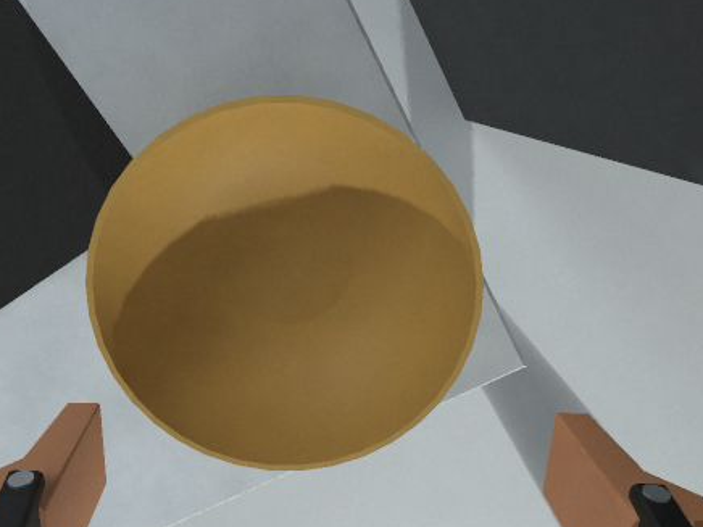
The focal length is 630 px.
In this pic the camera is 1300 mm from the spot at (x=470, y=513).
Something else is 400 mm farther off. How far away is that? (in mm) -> 1700 mm
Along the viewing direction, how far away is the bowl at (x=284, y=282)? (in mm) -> 302 mm
